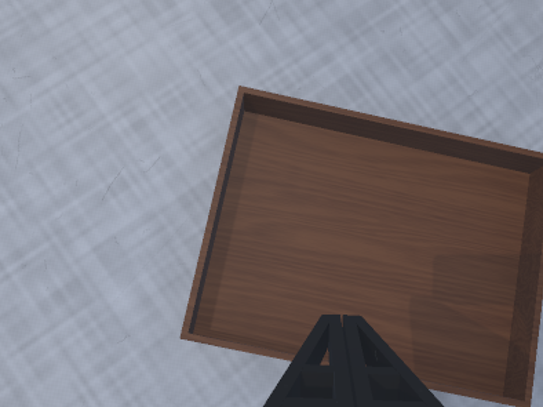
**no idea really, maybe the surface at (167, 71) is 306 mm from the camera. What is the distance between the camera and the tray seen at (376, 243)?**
about 314 mm

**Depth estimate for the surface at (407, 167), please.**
about 326 mm

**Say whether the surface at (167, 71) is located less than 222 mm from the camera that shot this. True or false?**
false

